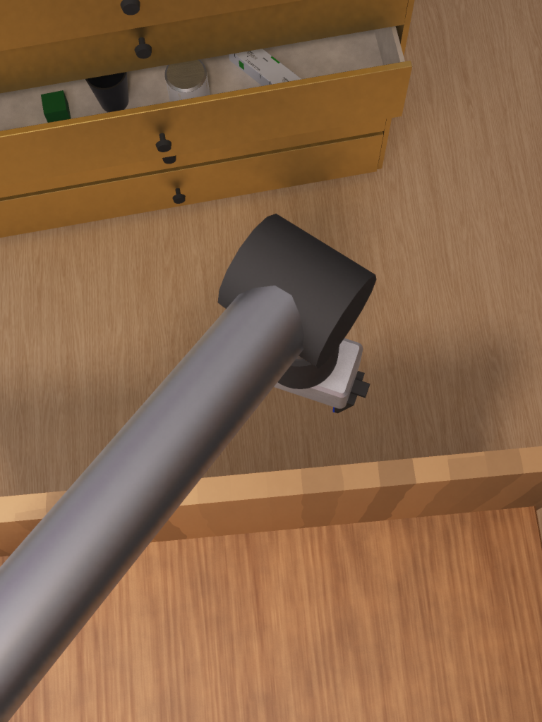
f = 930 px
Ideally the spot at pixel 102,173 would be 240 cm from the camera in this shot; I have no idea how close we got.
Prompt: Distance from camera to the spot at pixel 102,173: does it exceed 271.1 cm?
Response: no

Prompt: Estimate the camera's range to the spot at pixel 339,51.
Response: about 176.3 cm

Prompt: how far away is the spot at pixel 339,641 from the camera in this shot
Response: about 89.3 cm

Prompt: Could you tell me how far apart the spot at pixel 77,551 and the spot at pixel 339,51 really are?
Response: about 149.4 cm

